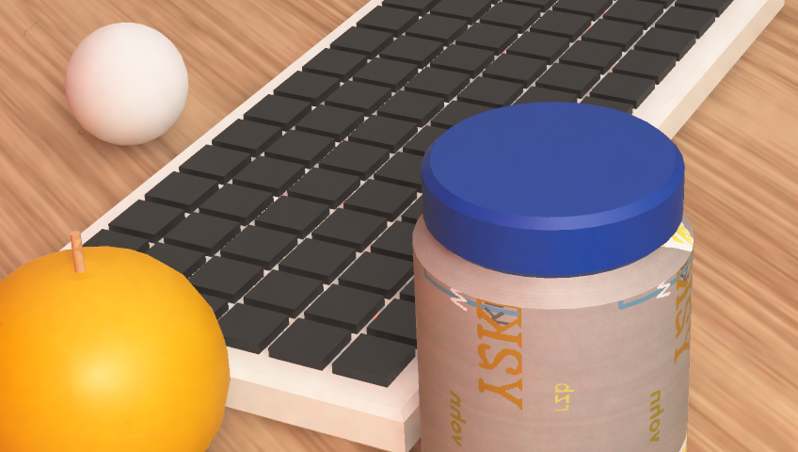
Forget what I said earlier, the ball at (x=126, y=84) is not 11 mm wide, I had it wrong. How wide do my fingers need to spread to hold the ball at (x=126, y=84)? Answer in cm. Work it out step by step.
Depth ~ 67.4 cm
Endpoints: (65, 84), (187, 84)
Size in the image = 187 - 65 = 122 px
Focal length ~ 2100 px
Real size = depth * size in the image / focal length = 67.4 * 122 / 2100 = 3.9 cm
